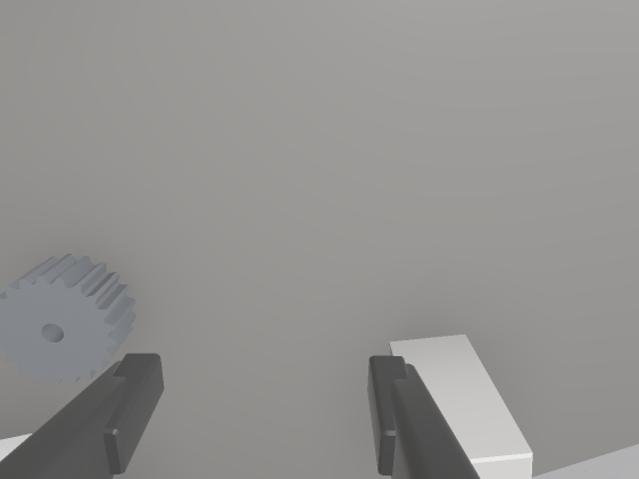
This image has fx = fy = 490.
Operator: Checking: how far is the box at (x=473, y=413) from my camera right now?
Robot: About 151mm.
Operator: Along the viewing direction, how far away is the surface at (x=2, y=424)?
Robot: About 207mm.
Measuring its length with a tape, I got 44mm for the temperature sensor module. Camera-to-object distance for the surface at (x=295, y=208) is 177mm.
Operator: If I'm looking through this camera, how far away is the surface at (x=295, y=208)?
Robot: 177mm.
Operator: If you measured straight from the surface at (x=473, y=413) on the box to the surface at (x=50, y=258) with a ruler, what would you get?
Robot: About 156mm.
